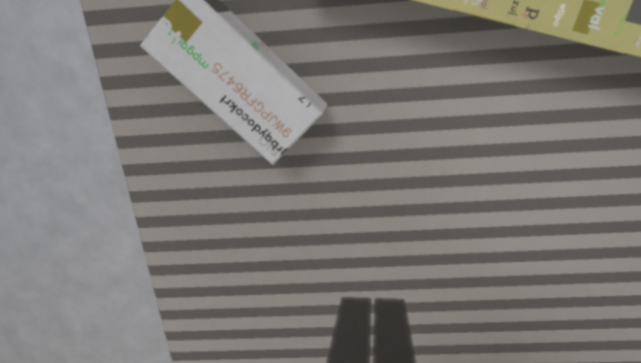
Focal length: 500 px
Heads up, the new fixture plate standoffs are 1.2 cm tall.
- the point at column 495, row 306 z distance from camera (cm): 25.1
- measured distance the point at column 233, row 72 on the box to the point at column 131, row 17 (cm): 5.6
